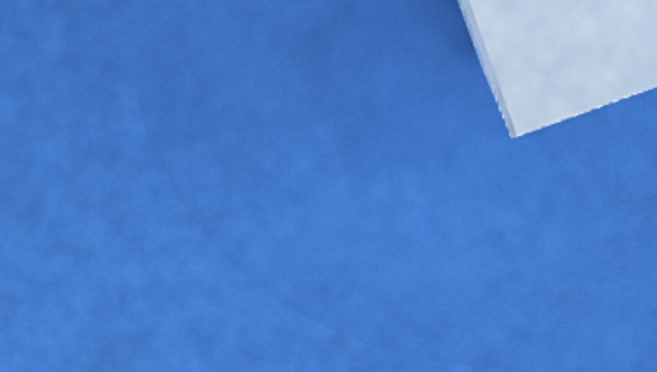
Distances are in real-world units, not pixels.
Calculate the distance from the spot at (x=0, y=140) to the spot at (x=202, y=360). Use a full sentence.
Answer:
The 3D distance between the spot at (x=0, y=140) and the spot at (x=202, y=360) comes to 5.4 centimetres.
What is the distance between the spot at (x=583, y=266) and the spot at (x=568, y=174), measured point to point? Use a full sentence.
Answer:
The distance from the spot at (x=583, y=266) to the spot at (x=568, y=174) is 2 centimetres.
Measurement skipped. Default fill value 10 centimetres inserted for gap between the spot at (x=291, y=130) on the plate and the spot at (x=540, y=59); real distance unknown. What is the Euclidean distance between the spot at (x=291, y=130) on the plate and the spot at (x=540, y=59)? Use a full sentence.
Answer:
In the real scene, the spot at (x=291, y=130) on the plate and the spot at (x=540, y=59) are separated by 4.2 centimetres, point to point.
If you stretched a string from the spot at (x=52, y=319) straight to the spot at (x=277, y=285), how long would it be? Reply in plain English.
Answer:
Straight-line distance, the spot at (x=52, y=319) to the spot at (x=277, y=285): 3.7 centimetres.
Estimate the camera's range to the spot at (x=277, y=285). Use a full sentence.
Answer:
Measured from the camera, the spot at (x=277, y=285) is 16.2 centimetres away.
